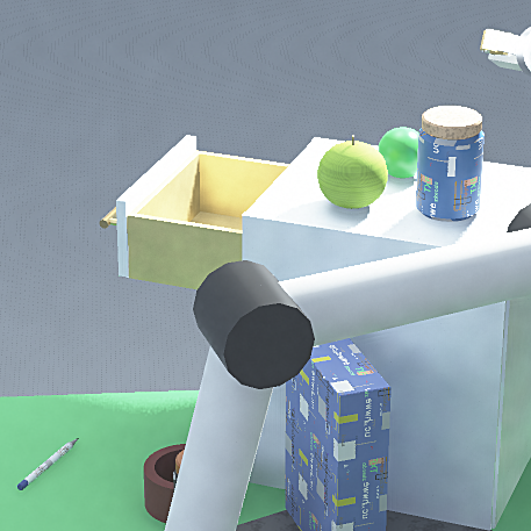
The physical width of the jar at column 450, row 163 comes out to 0.07 m.
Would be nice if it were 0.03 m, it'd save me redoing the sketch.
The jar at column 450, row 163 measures 0.07 m across.
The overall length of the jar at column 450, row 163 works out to 0.12 m.
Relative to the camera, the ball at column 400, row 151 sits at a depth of 2.24 m.
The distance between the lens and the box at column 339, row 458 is 2.1 m.
